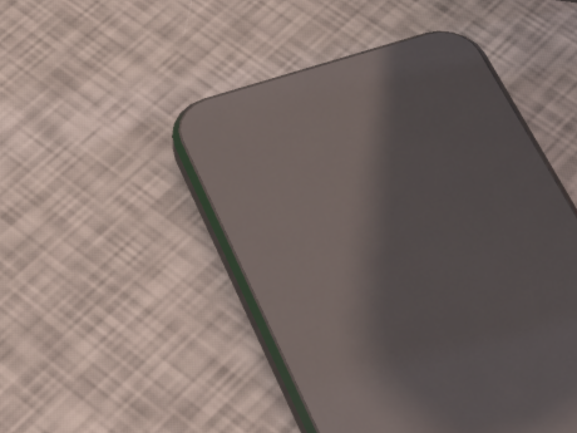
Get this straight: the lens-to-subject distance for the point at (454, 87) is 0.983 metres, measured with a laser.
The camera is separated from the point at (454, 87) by 0.983 metres.
